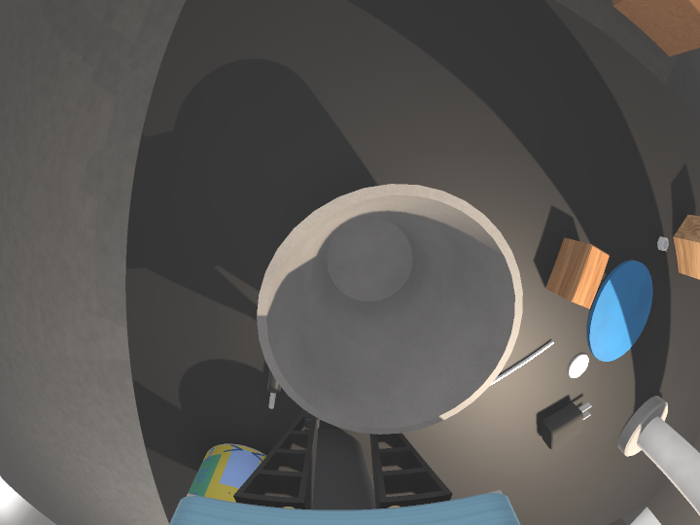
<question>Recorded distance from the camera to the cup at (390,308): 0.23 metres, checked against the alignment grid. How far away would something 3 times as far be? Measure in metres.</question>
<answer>0.69 metres</answer>
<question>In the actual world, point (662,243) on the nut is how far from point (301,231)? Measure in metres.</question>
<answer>0.423 metres</answer>
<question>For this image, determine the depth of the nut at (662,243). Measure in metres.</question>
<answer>0.24 metres</answer>
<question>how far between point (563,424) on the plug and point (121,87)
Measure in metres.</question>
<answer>1.887 metres</answer>
